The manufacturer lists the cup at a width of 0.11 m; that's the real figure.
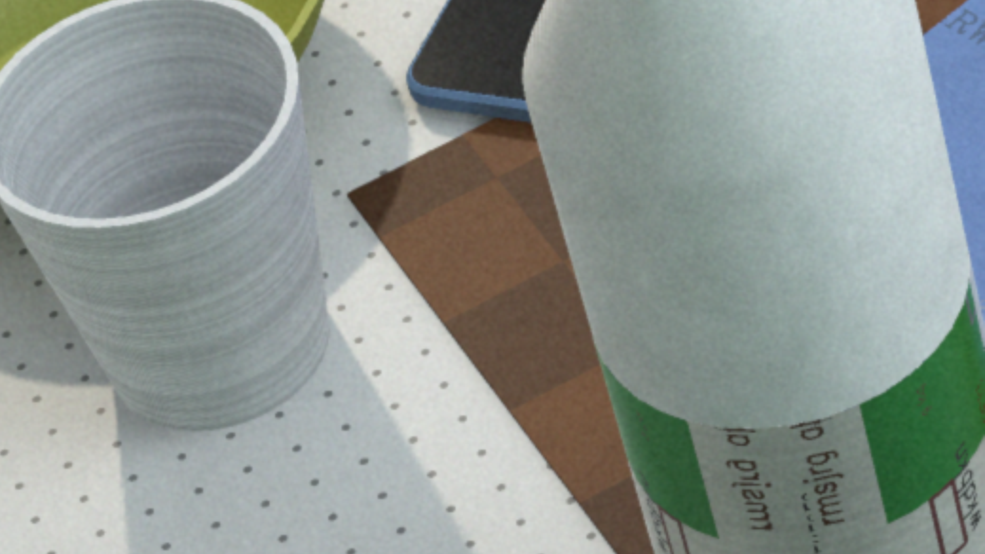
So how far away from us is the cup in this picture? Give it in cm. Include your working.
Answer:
Actual size ≈ 11.0 cm (given)
Opposite edges: (51, 287), (305, 130)
Apparent size = √((305 - 51)² + (287 - 130)²) = 299 px
Focal length ≈ 5520 px
Distance = focal length × actual size / apparent size = 5520 × 11.0 / 299 = 203.1 cm
